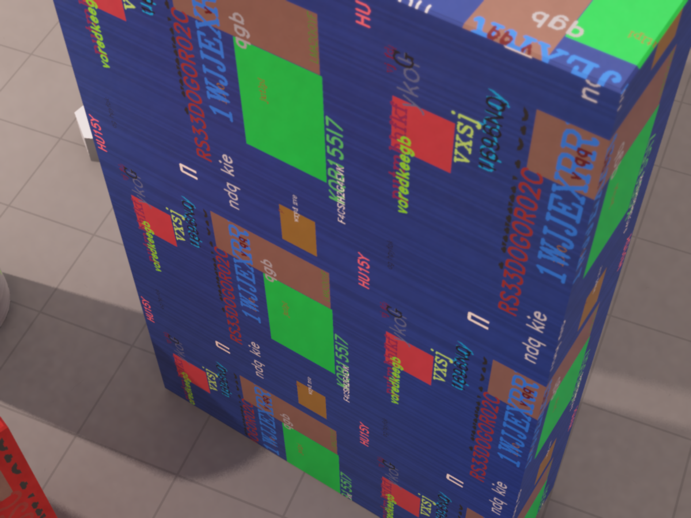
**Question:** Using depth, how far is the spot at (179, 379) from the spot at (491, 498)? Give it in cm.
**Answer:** 18 cm.

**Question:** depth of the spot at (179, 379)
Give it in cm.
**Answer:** 55 cm.

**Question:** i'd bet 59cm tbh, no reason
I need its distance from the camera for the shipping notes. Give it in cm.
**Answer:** 55 cm.

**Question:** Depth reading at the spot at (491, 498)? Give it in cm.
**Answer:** 44.3 cm.

